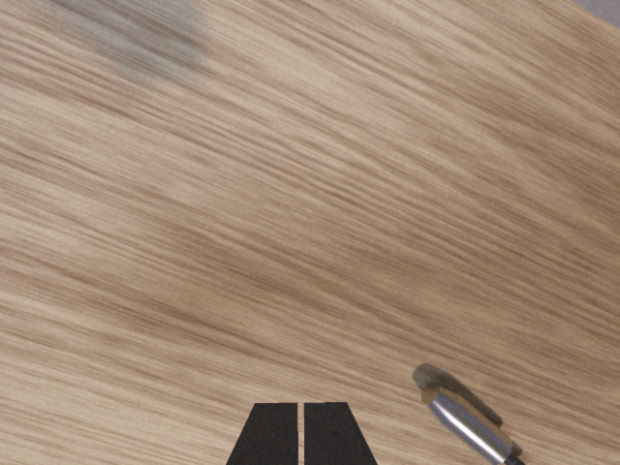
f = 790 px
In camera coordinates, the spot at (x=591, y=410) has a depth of 211 millimeters.
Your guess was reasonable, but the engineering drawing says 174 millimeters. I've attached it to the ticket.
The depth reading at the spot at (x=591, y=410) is 174 millimeters.
